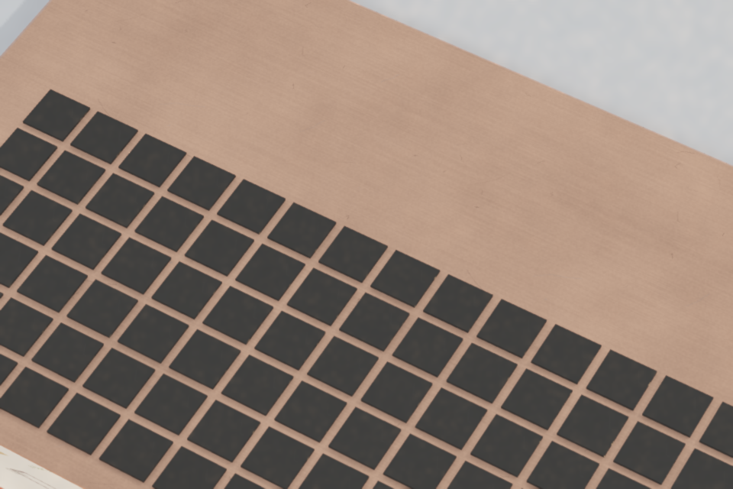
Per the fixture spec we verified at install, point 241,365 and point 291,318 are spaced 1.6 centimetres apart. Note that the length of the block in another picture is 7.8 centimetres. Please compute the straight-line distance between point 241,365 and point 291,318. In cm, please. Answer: 1.6 centimetres
